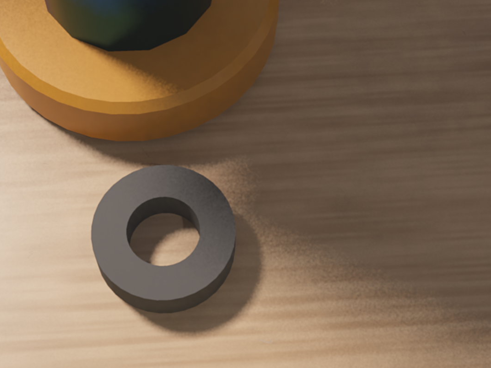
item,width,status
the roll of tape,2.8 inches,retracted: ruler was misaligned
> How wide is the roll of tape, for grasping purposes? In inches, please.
2.4 inches.
